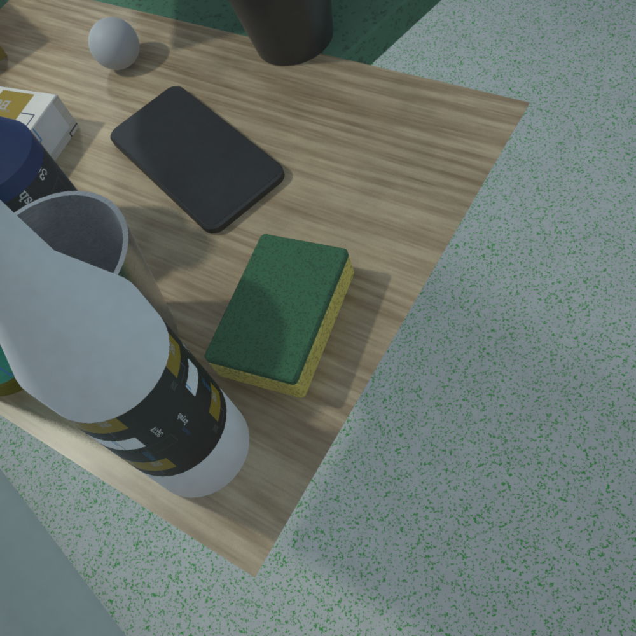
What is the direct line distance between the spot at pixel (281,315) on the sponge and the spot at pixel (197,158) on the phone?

16.7 cm.

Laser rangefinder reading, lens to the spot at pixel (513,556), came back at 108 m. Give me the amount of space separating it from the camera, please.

It looks closer to 108 cm, so I'd double-check that 108 m.

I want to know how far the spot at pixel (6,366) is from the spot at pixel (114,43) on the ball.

28.3 cm.

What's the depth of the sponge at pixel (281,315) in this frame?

40.2 cm.

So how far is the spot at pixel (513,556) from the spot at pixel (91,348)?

97.5 cm.

